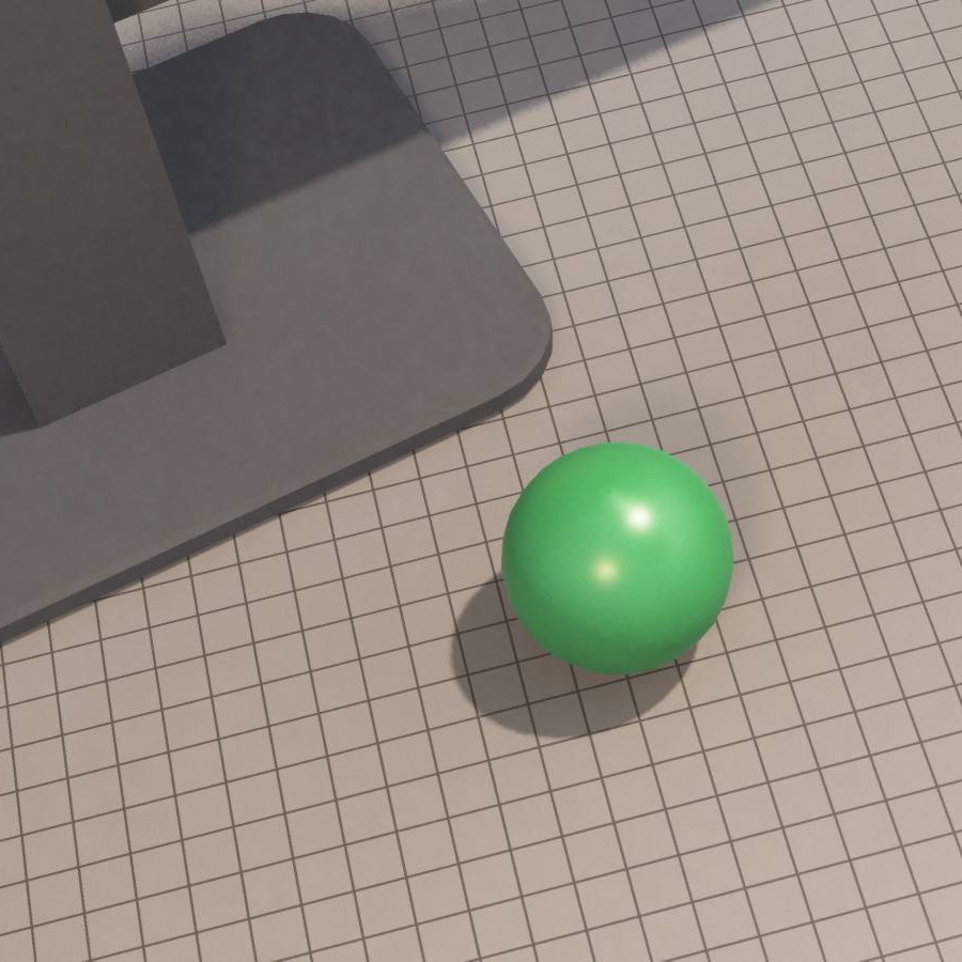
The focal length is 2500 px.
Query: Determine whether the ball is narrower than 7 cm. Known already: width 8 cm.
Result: No.
